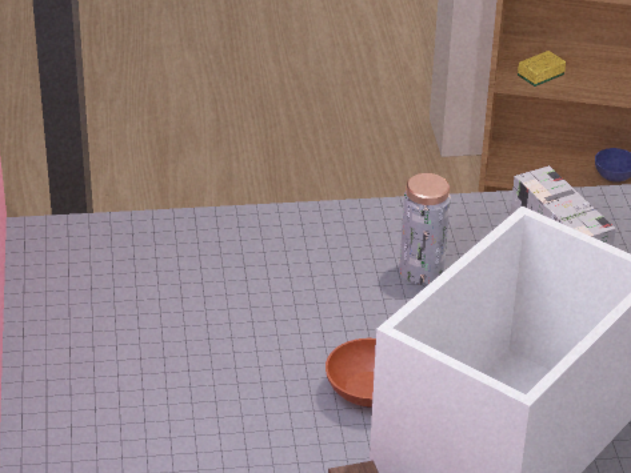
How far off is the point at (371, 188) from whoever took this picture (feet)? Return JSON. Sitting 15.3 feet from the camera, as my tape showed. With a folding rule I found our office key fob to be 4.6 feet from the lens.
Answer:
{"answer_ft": 15.3}
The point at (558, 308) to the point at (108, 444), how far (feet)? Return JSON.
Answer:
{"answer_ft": 2.1}
